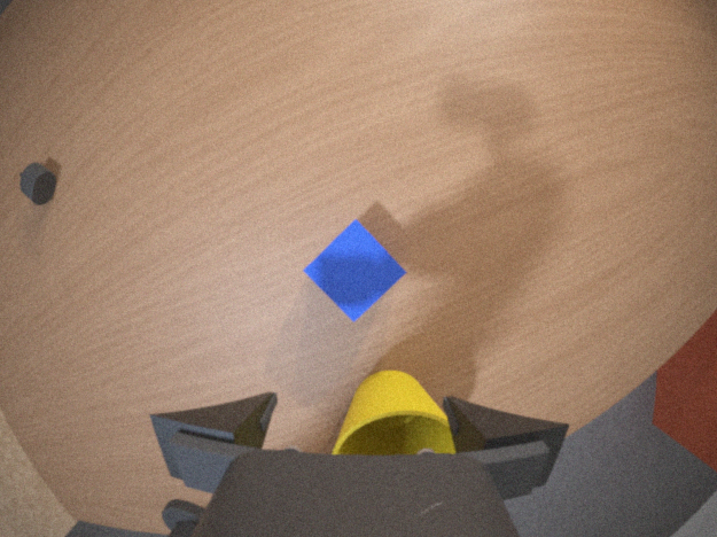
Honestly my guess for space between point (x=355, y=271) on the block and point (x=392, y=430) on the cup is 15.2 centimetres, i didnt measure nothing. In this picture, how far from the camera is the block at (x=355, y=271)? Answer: Around 19.3 centimetres.
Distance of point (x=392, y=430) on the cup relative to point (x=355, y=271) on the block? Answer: It comes to 15.5 centimetres.
